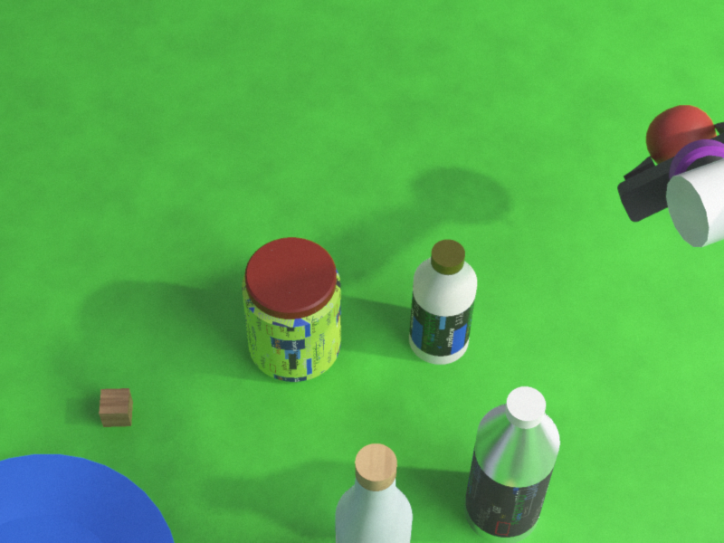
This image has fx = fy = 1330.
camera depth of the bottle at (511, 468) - 106 cm
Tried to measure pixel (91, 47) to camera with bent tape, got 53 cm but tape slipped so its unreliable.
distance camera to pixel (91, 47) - 150 cm
